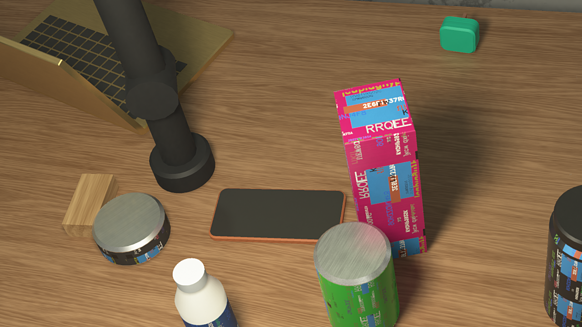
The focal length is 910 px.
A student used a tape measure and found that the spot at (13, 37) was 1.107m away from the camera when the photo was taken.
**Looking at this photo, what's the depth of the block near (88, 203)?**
0.894m

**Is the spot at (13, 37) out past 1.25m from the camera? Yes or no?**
no

